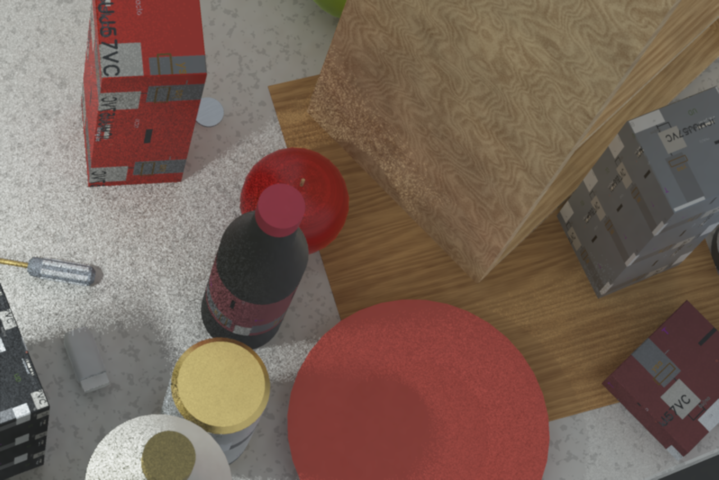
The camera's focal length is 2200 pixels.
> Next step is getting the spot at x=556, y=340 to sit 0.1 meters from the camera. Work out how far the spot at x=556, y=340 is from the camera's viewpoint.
1.6 meters
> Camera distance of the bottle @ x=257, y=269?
1.4 meters
